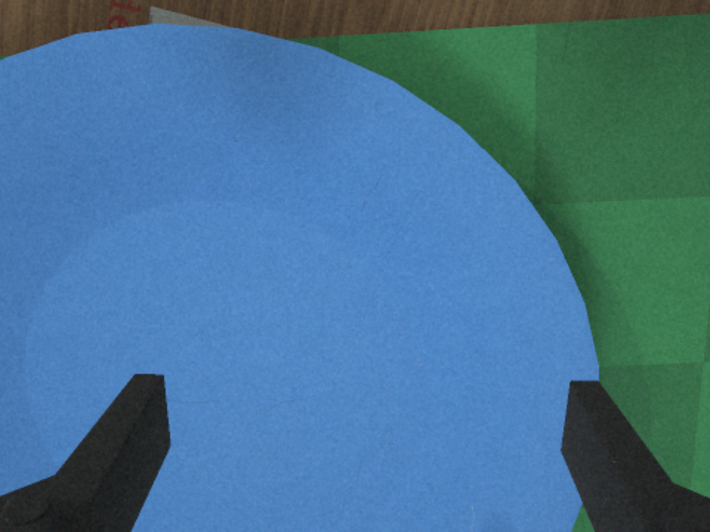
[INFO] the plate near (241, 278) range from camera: 0.207 m
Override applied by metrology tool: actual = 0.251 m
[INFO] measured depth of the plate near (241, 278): 0.251 m
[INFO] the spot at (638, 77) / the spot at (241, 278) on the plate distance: 0.152 m
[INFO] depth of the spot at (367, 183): 0.227 m
